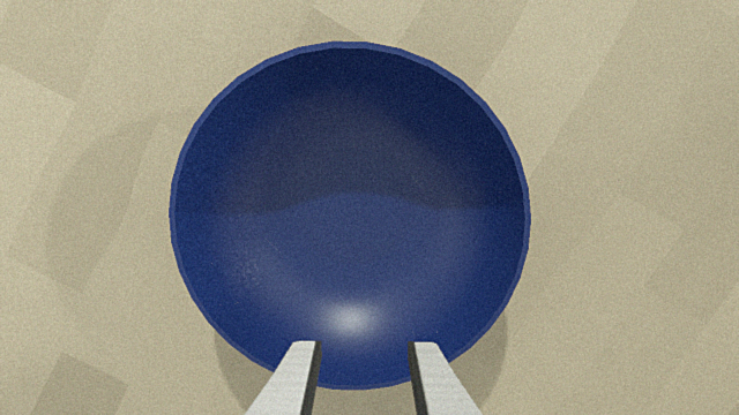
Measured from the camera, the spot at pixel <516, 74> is 271 millimeters away.
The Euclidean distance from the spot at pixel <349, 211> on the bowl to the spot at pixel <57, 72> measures 187 millimeters.
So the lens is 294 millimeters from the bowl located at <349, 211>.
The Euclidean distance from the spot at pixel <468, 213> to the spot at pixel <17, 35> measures 282 millimeters.
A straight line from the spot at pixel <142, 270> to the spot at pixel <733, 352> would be 391 millimeters long.
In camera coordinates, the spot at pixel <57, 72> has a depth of 283 millimeters.
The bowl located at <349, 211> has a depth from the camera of 294 millimeters.
